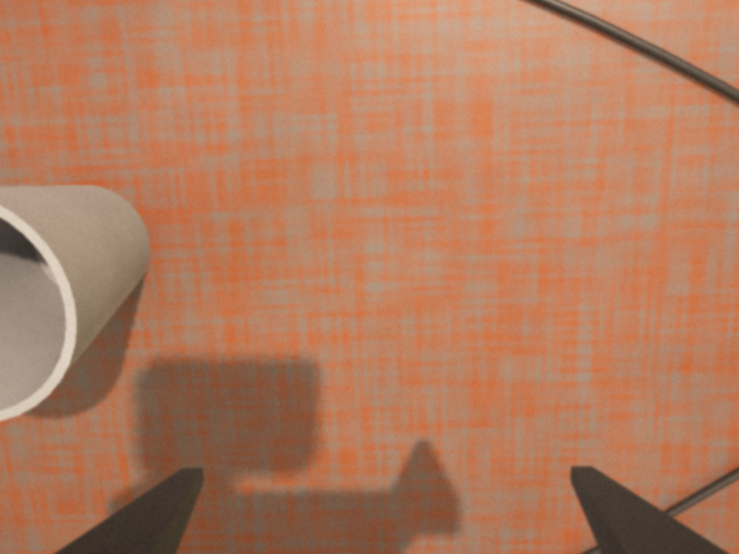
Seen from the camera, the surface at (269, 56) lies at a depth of 24.5 centimetres.
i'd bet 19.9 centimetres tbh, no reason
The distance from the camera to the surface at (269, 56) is 24.5 centimetres.
